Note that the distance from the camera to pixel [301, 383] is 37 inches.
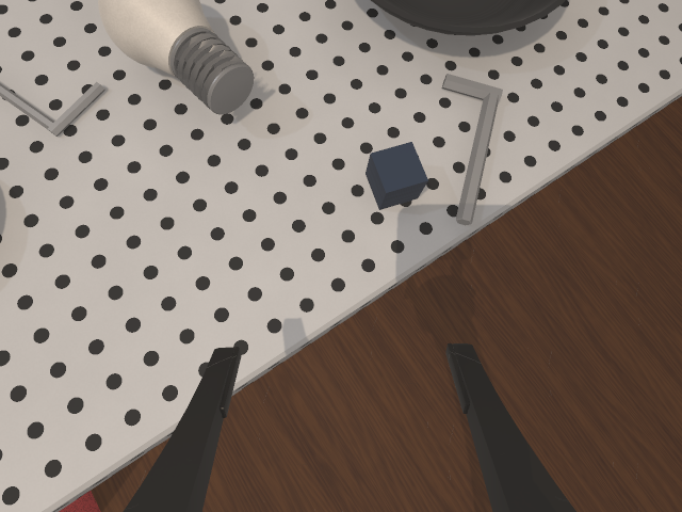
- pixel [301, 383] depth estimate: 37 inches
